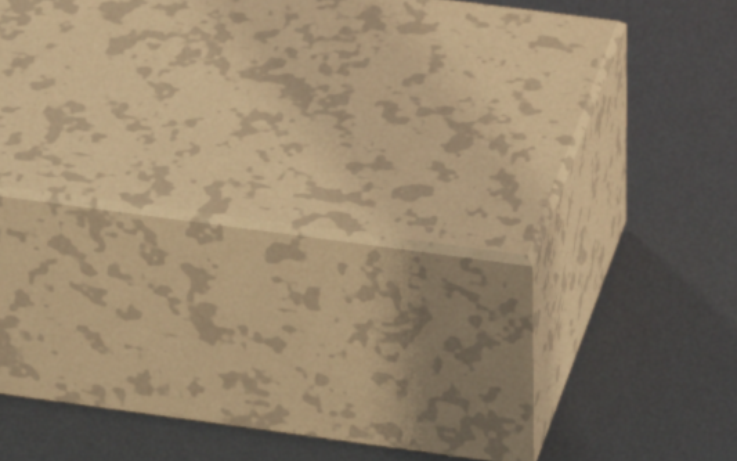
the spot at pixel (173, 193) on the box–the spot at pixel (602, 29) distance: 0.06 metres
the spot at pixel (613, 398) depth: 0.83 metres
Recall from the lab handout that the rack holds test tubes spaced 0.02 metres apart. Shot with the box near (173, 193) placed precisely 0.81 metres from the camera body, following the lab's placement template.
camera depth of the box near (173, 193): 0.81 metres
